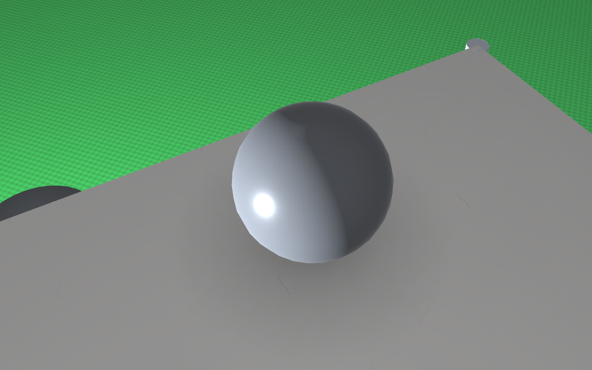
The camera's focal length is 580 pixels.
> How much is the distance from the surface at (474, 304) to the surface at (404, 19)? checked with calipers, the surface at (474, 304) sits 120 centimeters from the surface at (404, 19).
I get 120 centimeters.
